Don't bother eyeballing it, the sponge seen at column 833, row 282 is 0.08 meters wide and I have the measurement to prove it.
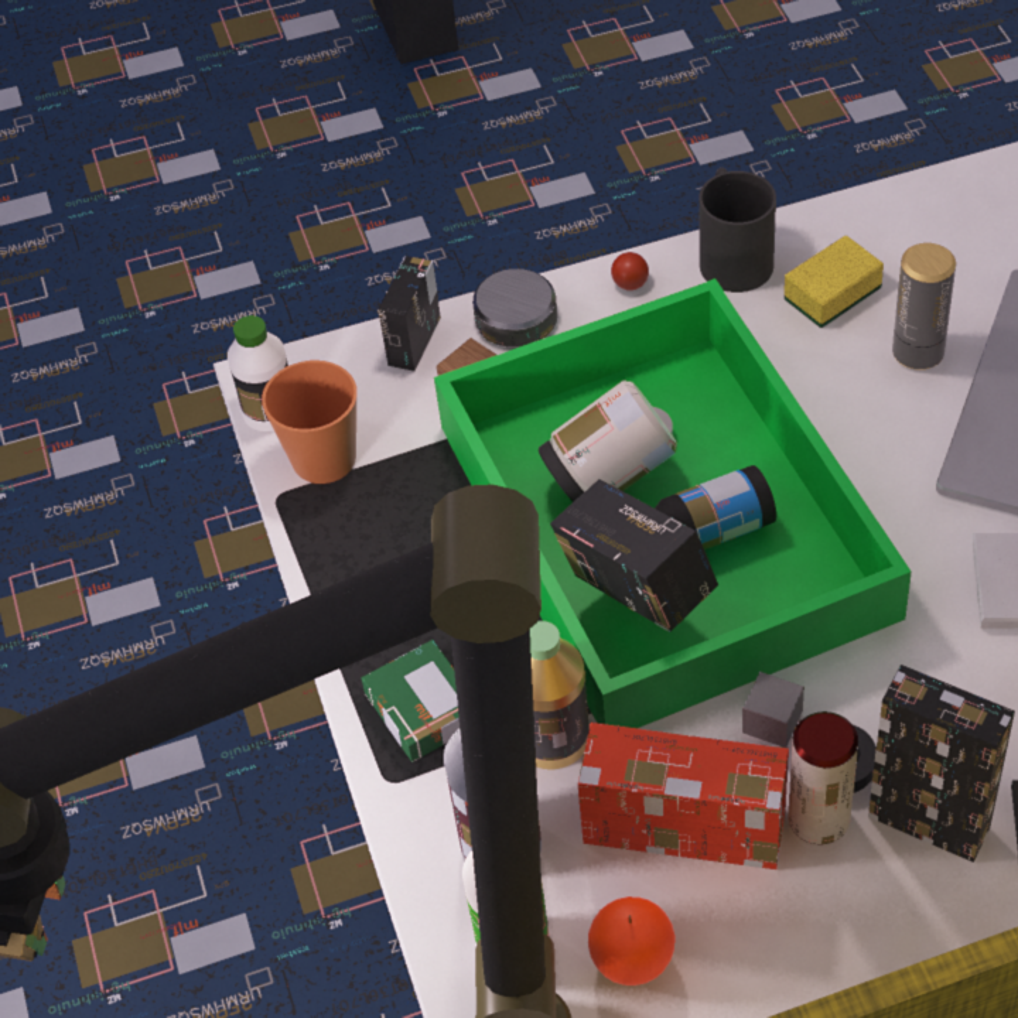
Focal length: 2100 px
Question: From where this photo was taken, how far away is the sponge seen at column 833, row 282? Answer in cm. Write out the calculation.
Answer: Real size ≈ 8.0 cm (as stated)
Edges: (815, 255), (851, 307)
Size in the image = √((851 − 815)² + (307 − 255)²) = 63 px
Depth = focal length × real size / size in the image = 2100 × 8.0 / 63 = 266.7 cm
